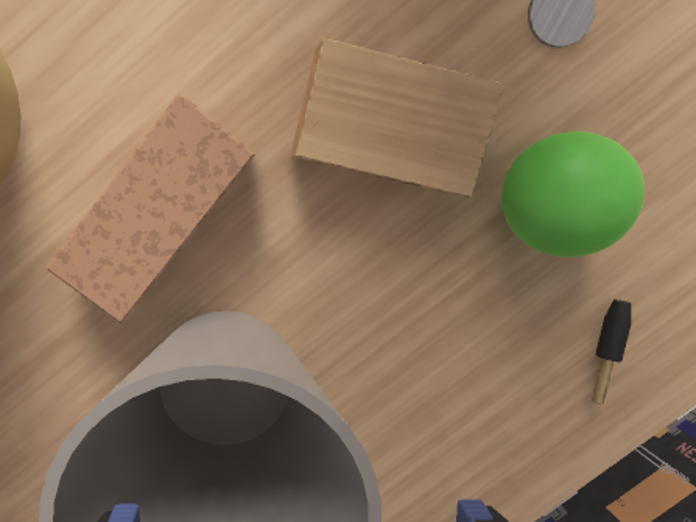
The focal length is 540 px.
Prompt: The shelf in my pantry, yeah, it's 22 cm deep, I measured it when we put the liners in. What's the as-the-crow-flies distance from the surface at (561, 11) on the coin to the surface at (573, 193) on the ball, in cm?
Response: Roughly 7 cm.

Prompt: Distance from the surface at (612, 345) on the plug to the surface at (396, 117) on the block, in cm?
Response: Straight line: 12 cm.

